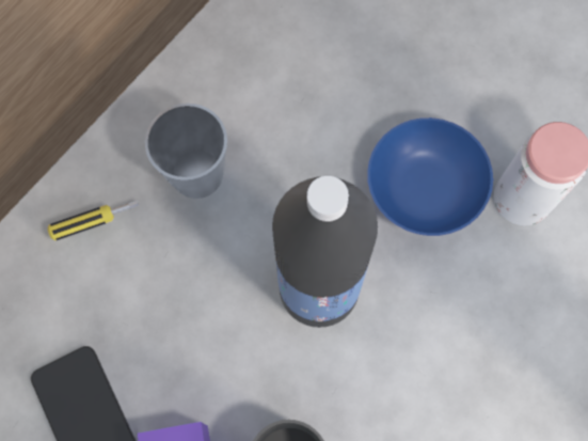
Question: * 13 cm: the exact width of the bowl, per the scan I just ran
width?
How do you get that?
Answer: Actual size = 13.0 cm (given)
So the width is 13.0 cm.
